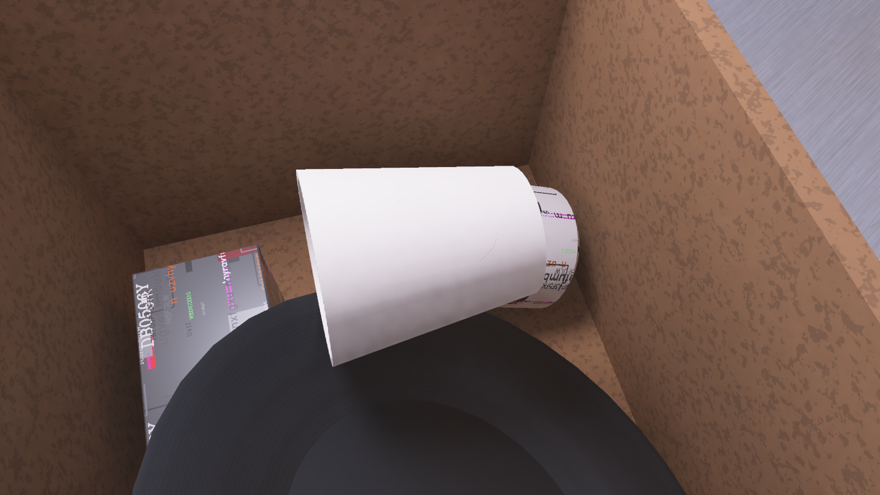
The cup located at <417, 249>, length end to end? Roughly 83 mm.
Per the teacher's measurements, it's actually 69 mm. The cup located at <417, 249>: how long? The stated value is 69 mm.
